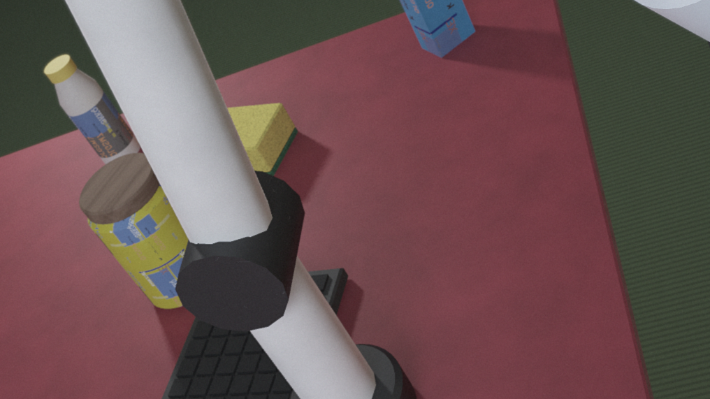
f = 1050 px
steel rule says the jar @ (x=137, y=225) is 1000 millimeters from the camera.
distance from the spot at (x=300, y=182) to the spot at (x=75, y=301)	284 millimeters
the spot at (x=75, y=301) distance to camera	1163 millimeters
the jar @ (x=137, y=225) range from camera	1000 millimeters
